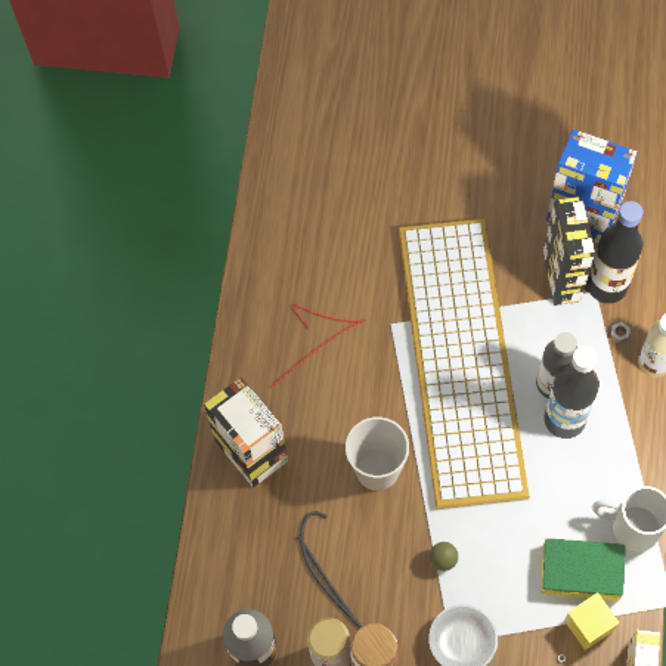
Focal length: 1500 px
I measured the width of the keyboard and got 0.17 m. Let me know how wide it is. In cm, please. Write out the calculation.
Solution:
Real size ≈ 17.0 cm, as given
Answer: 17.0 cm
